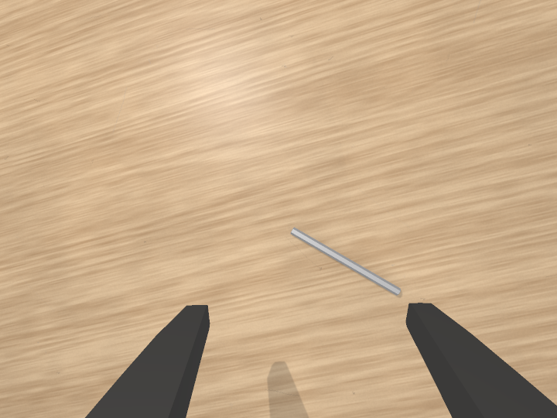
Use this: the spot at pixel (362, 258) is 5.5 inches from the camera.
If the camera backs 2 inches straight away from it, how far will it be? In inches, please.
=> 7.5 inches.
